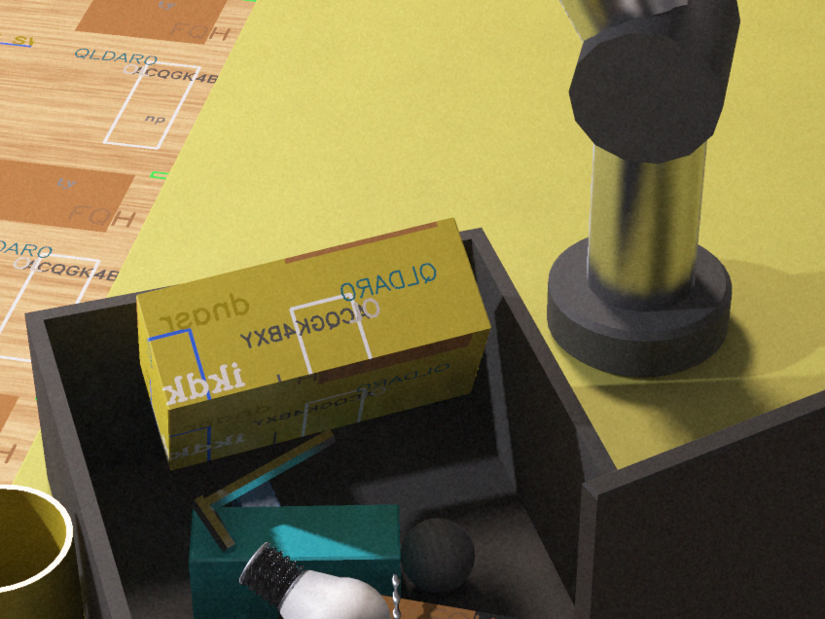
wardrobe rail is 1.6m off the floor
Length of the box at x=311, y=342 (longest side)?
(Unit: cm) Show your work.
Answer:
Depth ≈ 119.0 cm
Endpoints: (146, 384), (481, 298)
Span in the image = sqrt((481 - 146)^2 + (384 - 298)^2) = 346 px
Focal length ≈ 2340 px
Actual span = depth * span in the image / focal length = 119.0 * 346 / 2340 = 17.6 cm
